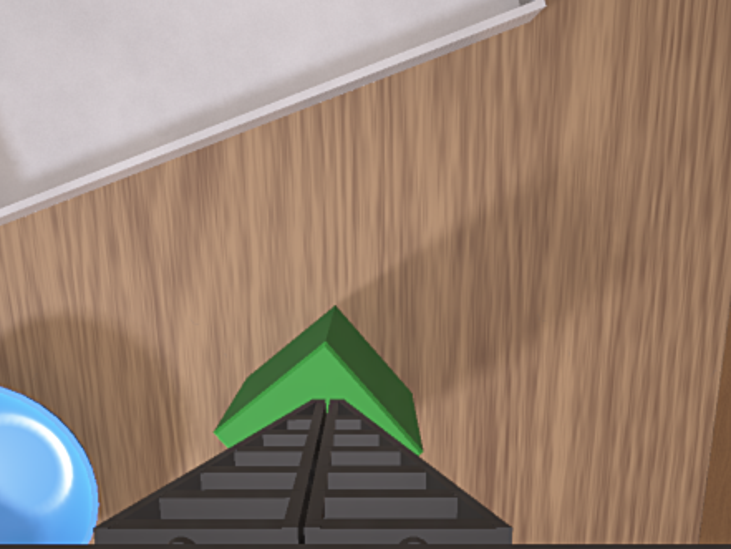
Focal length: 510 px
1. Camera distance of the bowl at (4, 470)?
Roughly 0.265 metres
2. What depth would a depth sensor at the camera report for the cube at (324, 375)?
Roughly 0.195 metres
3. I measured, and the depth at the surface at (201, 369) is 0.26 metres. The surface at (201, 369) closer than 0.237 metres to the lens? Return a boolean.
False
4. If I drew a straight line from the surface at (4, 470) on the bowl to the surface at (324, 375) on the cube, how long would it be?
Roughly 0.202 metres
